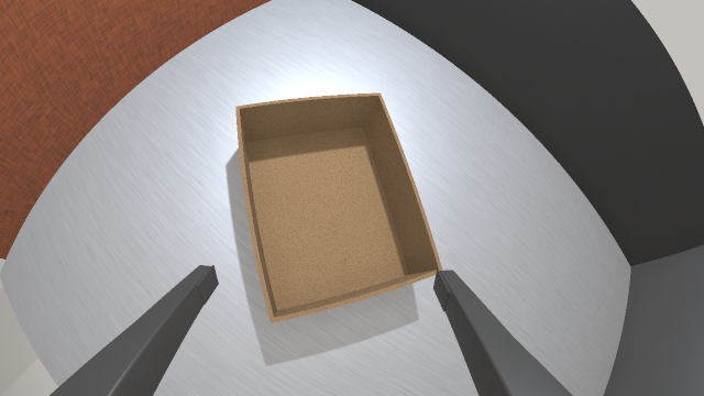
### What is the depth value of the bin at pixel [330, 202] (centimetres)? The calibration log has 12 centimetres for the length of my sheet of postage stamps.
approximately 38.6 centimetres

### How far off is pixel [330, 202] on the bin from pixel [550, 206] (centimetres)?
approximately 52 centimetres

